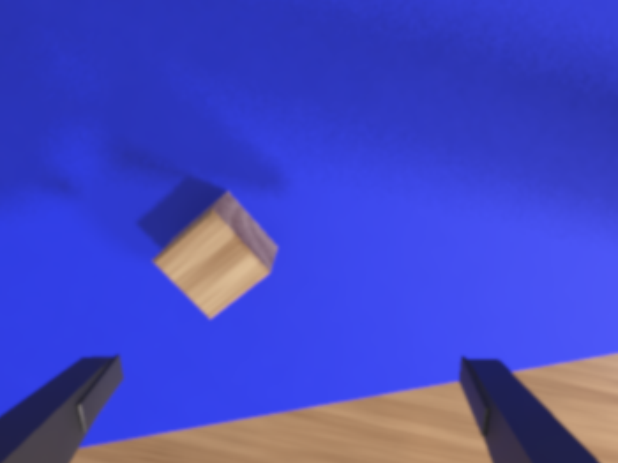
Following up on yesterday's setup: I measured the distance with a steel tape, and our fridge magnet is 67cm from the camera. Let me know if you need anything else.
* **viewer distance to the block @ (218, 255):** 16.4cm.
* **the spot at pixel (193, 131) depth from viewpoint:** 18.2cm.
